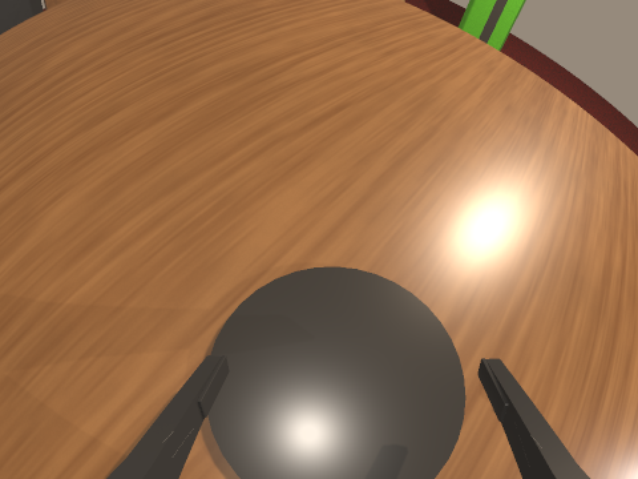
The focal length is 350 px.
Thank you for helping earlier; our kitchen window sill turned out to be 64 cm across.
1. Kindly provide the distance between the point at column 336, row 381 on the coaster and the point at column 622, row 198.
about 30 cm
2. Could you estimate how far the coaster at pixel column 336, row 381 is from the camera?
about 12.2 cm
